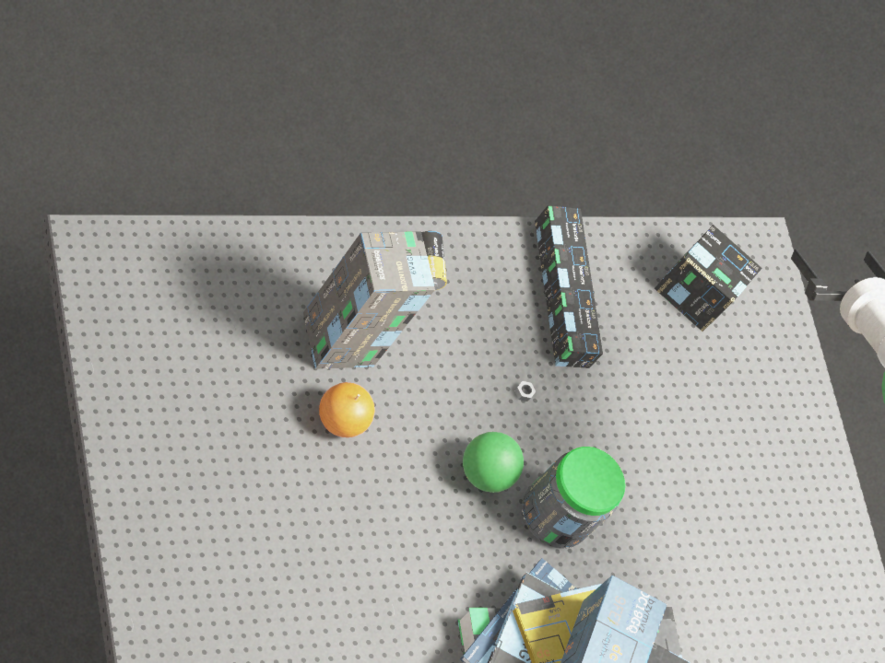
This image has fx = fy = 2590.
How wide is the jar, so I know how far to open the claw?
Approximately 0.3 feet.

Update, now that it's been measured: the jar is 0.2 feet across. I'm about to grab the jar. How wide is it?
0.2 feet

